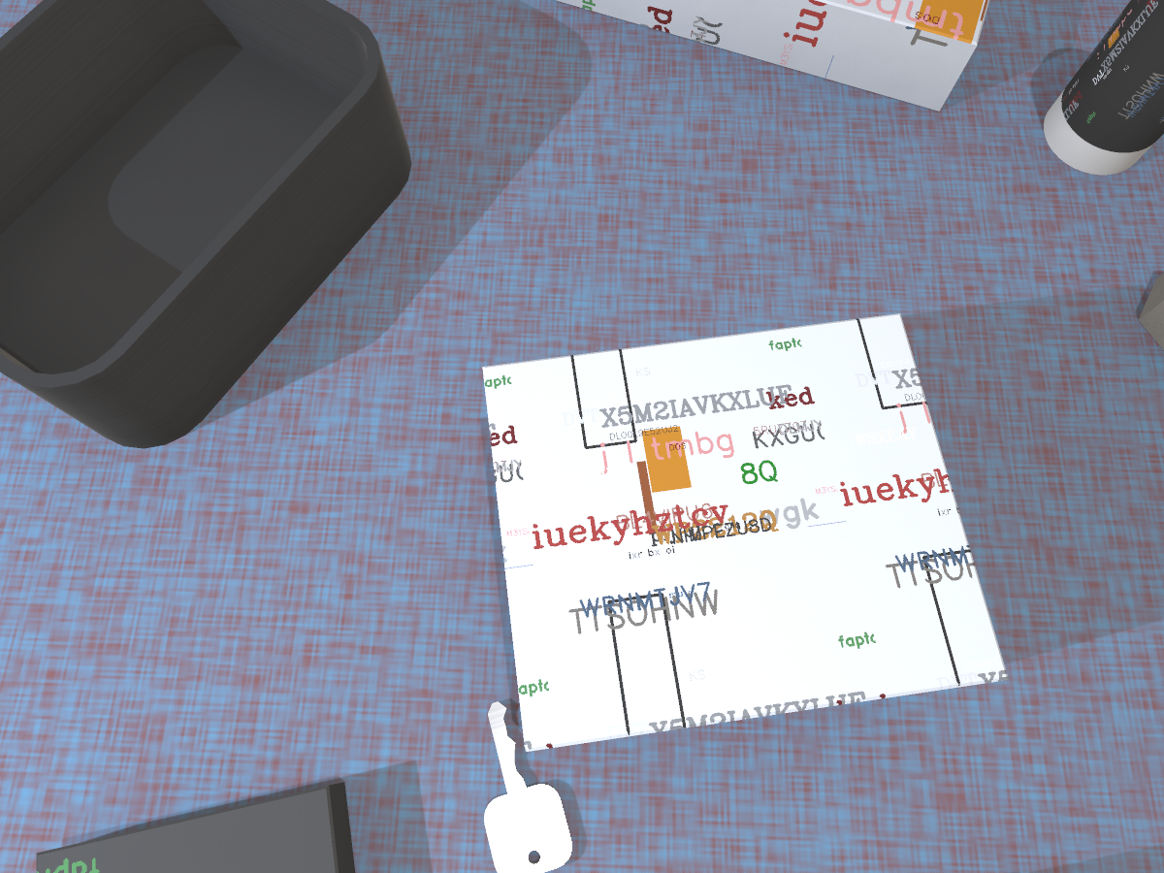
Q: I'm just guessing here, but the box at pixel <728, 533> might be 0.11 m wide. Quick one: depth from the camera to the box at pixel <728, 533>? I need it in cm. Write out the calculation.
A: Actual size: about 12.8 cm
Opposite edges: (503, 559), (953, 492)
Apparent size = sqrt((953 - 503)^2 + (559 - 492)^2) = 455 px
Focal length: about 850 px
Depth = focal length * actual size / apparent size = 850 * 12.8 / 455 = 23.9 cm
